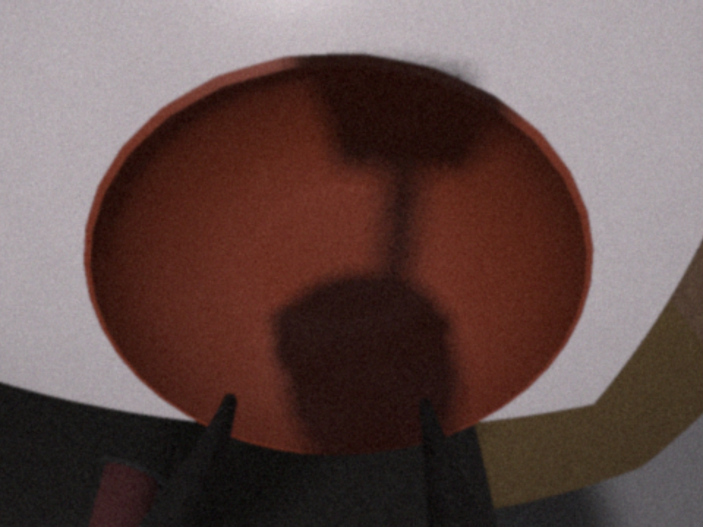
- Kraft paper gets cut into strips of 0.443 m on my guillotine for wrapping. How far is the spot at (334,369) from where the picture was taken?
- I'd say 0.207 m.
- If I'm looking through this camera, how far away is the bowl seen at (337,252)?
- Roughly 0.171 m.
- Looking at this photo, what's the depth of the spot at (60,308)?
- Around 0.197 m.
